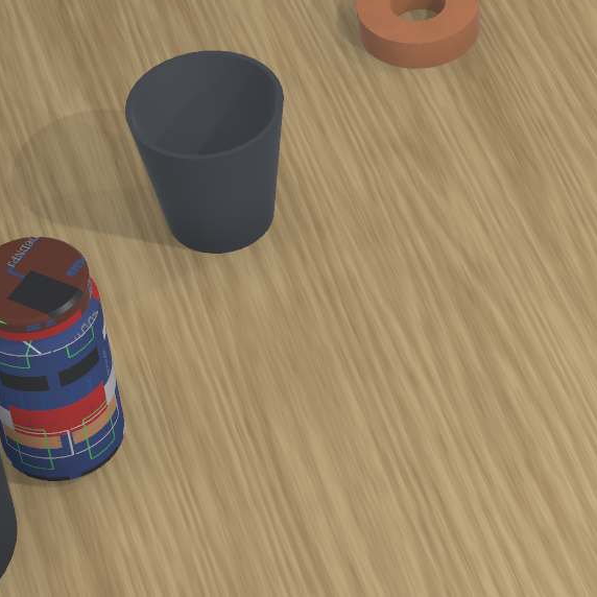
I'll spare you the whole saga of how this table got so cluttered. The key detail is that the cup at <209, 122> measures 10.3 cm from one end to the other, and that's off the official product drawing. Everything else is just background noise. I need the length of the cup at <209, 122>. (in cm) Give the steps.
Actual span = 10.3 cm, as given
Answer: 10.3 cm
